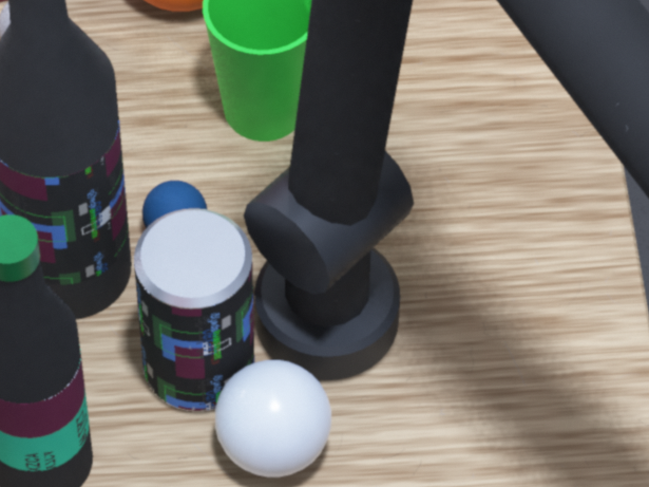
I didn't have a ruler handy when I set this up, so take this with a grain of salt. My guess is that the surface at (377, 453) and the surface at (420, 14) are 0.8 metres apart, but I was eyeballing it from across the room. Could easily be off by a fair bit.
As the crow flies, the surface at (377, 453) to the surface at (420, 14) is 0.32 metres.
